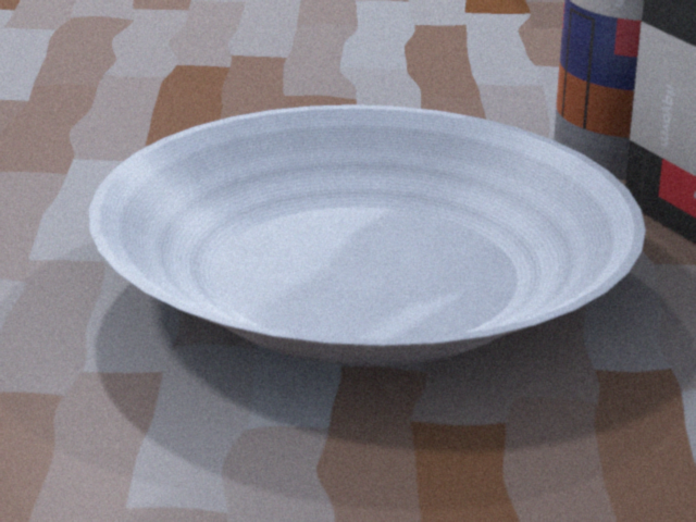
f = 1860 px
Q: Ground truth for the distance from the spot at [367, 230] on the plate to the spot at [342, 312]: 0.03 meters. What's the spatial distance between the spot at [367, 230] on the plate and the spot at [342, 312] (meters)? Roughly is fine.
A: 0.03 meters
